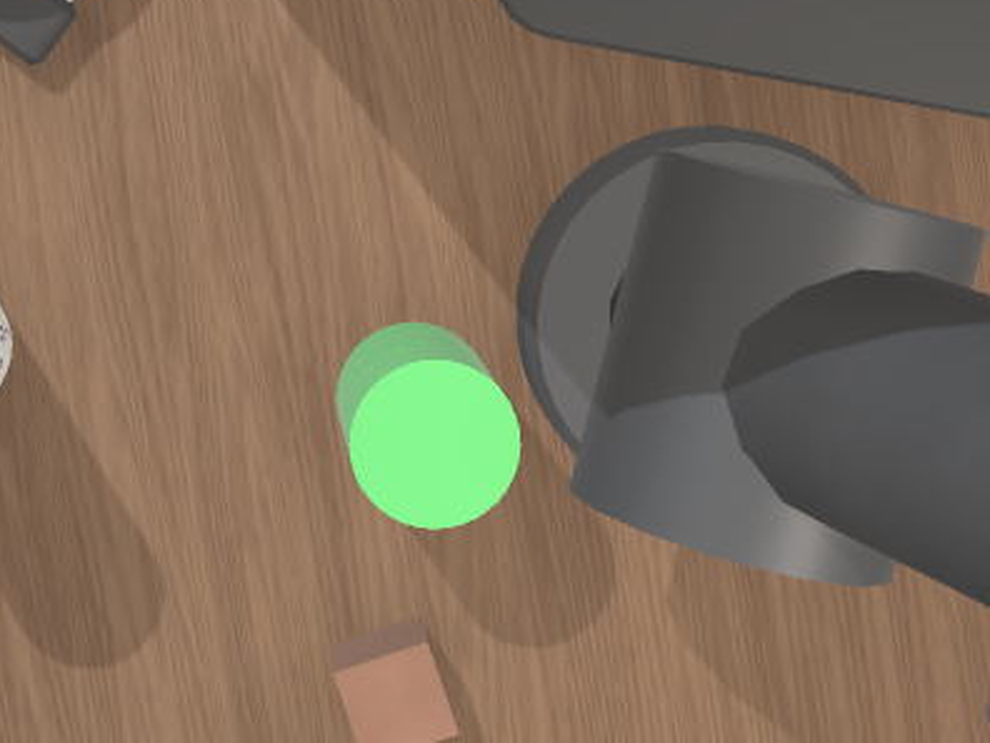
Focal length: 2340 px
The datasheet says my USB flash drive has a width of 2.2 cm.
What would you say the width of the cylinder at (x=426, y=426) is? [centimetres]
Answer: 5.5 centimetres
